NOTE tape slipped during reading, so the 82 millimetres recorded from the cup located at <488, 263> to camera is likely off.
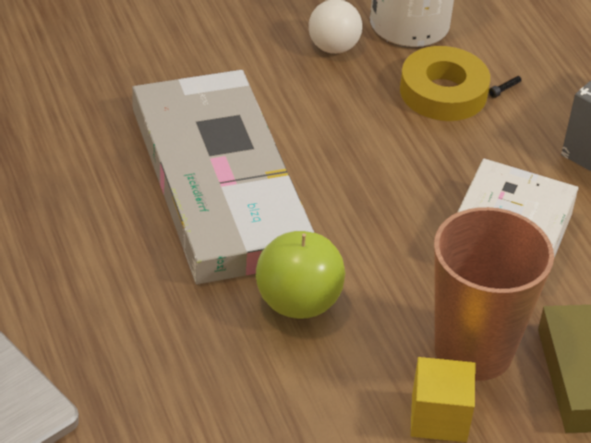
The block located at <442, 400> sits 1064 millimetres from the camera.
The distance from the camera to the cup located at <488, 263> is 1127 millimetres.
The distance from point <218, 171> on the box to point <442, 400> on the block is 263 millimetres.
